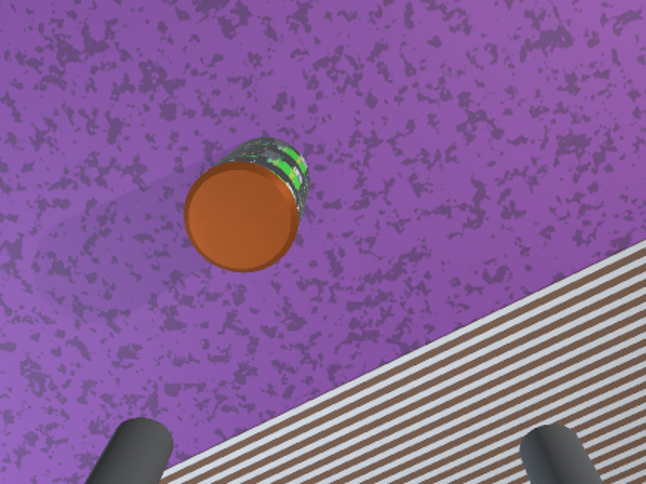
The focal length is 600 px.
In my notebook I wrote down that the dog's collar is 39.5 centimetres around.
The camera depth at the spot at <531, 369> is 142.5 centimetres.
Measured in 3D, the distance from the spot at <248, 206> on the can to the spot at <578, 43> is 27 centimetres.
